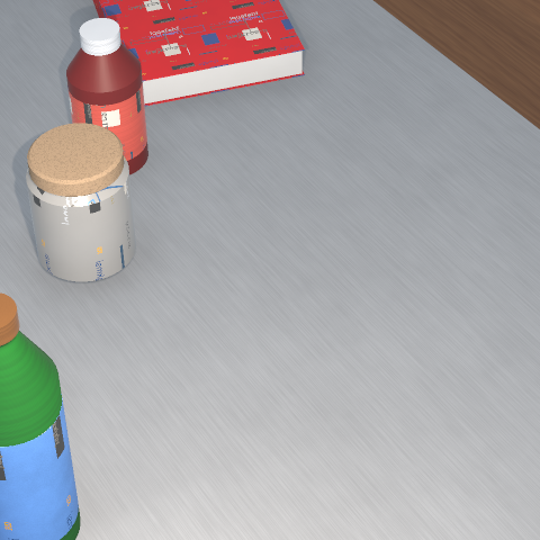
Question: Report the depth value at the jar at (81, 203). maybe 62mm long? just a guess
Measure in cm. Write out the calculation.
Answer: Physical size: about 11.4 cm
Edge pixels: (70, 123), (92, 281)
Apparent size = sqrt((92 - 70)^2 + (281 - 123)^2) = 160 px
Focal length: about 1550 px
Distance = focal length * physical size / apparent size = 1550 * 11.4 / 160 = 110.4 cm
